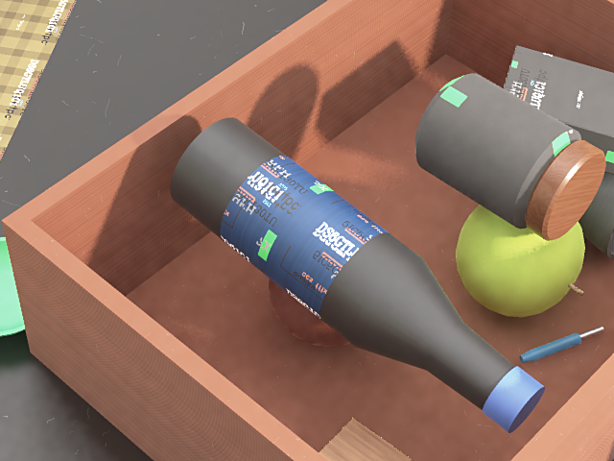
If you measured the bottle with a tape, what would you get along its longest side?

roughly 235 mm

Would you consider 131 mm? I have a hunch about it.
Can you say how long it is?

roughly 235 mm

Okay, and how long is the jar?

roughly 109 mm

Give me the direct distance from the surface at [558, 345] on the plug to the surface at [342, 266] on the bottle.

roughly 183 mm

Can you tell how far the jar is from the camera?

roughly 723 mm

